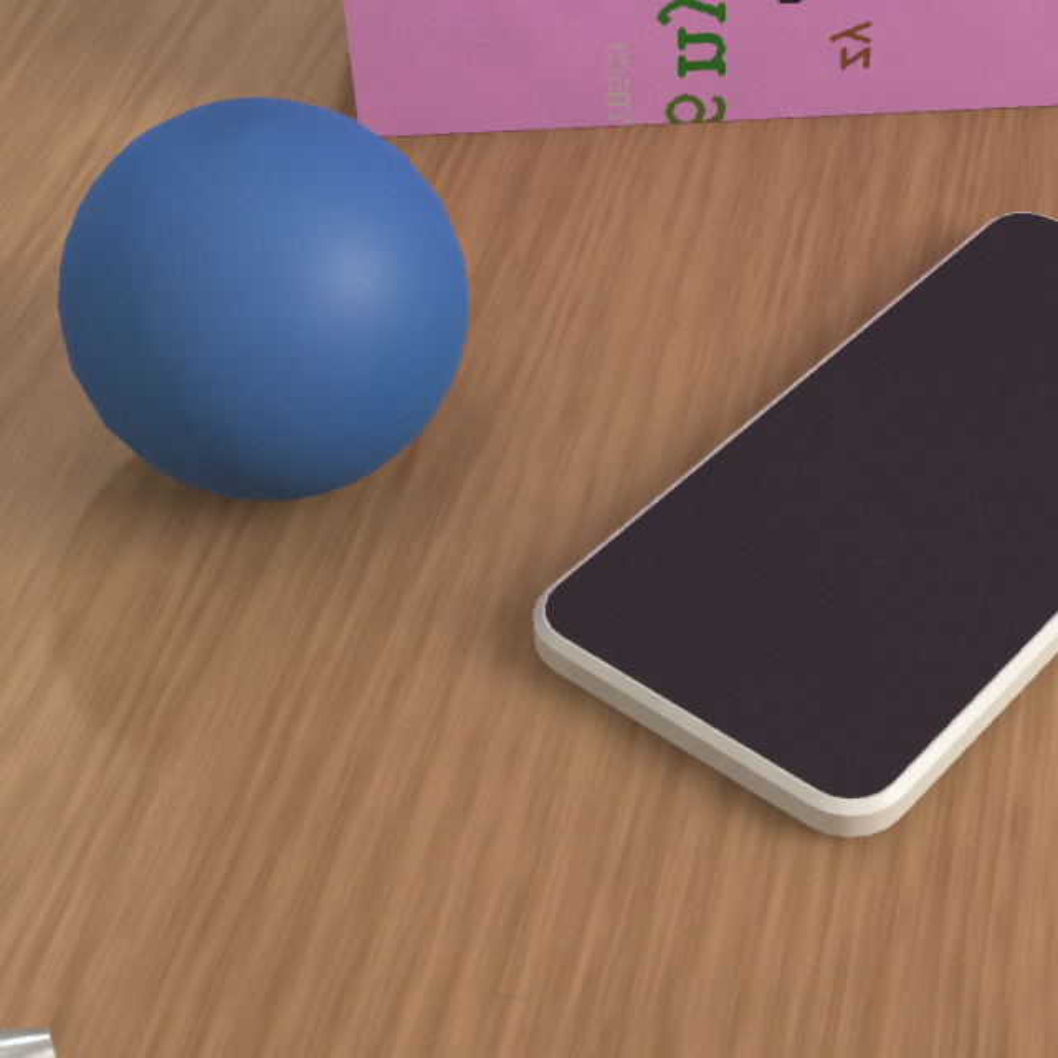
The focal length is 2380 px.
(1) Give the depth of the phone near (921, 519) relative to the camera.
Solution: 398 mm
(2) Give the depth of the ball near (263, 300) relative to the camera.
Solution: 364 mm
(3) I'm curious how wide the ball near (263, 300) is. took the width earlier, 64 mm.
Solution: 64 mm
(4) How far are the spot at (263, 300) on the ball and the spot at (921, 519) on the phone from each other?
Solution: 113 mm
